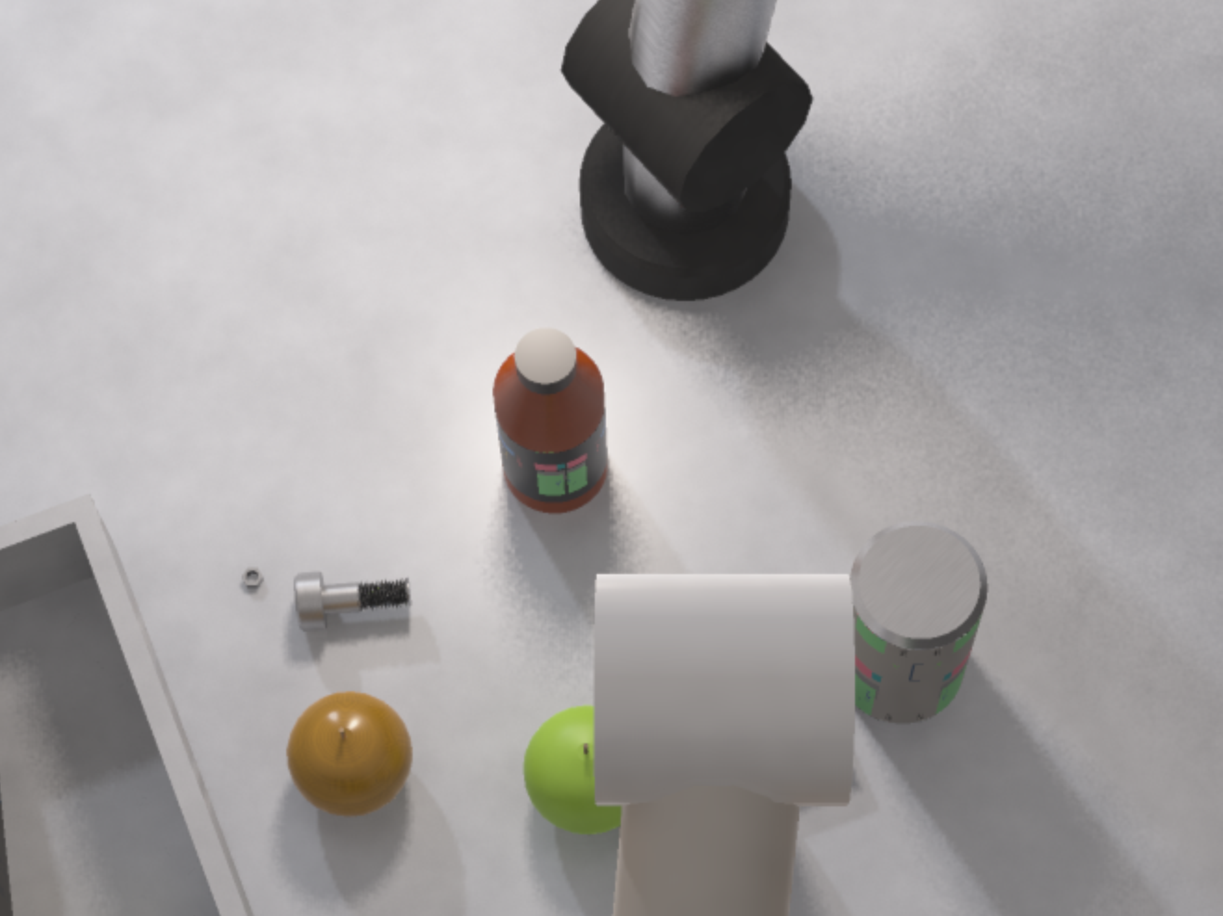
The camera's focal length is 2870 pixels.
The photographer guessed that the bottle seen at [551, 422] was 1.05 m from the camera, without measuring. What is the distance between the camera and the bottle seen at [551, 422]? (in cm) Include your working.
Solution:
Actual size: about 5.5 cm
Edges: (496, 426), (605, 414)
Size in pixels = sqrt((605 - 496)^2 + (426 - 414)^2) = 110 px
Distance from the camera = focal length * actual size / size in pixels = 2870 * 5.5 / 110 = 143.5 cm
